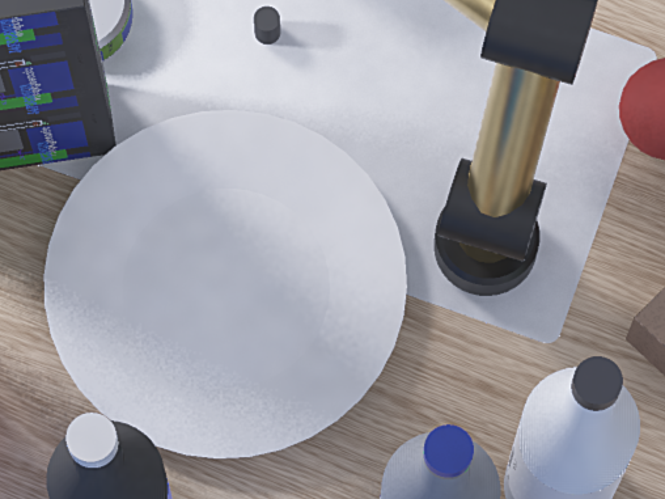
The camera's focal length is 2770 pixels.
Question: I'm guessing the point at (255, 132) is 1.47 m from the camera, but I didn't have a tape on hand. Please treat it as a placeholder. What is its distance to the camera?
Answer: I'd estimate 2.01 m.

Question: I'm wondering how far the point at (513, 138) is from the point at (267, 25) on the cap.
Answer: The distance is about 0.27 m.

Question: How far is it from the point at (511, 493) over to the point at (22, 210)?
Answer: I'd say 0.41 m.

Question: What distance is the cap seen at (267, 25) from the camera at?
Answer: Depth: 2.03 m.

